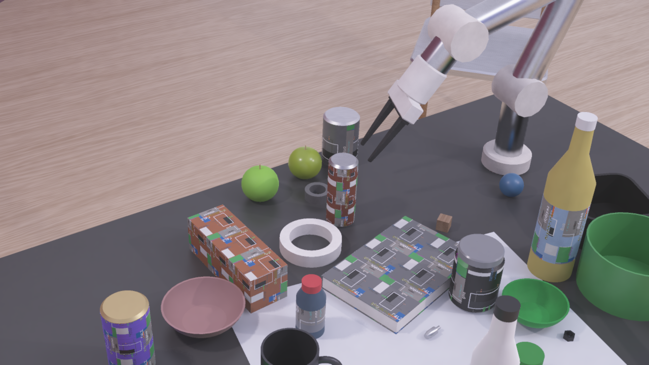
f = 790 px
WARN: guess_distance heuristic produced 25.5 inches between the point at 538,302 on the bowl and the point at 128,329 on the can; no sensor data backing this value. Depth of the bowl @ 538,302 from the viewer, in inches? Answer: 51 inches
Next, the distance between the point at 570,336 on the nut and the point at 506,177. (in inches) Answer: 15.6 inches
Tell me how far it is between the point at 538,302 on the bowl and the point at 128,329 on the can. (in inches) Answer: 25.8 inches
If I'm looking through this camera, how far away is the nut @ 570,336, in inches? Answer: 48.4 inches
